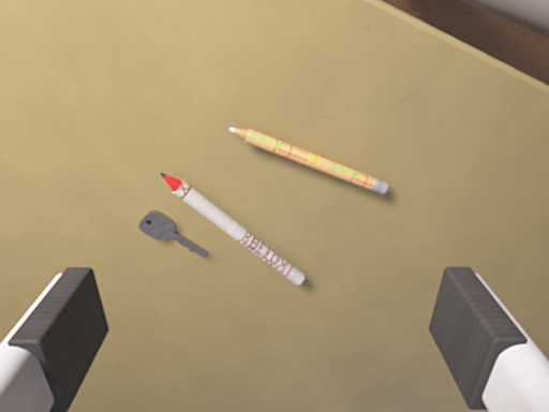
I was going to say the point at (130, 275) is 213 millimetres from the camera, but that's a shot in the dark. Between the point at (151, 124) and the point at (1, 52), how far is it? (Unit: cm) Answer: That's roughly 8.1 centimeters.
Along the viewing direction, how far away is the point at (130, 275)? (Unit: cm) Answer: I'd estimate 29.6 centimeters.
